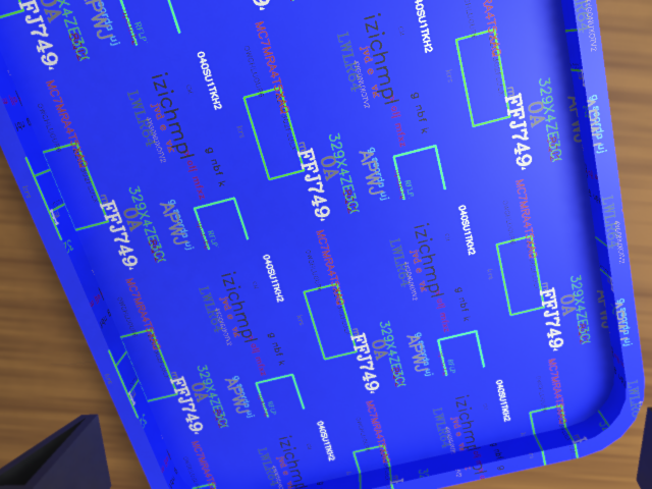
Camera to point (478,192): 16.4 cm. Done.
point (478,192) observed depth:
16.4 cm
